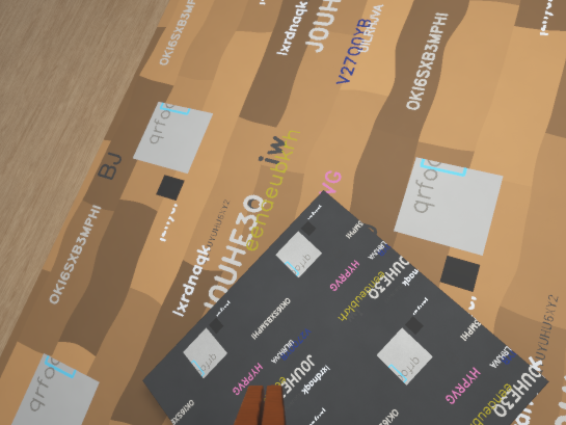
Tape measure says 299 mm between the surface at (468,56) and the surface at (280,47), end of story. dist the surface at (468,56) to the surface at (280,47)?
You said it's 299 mm.
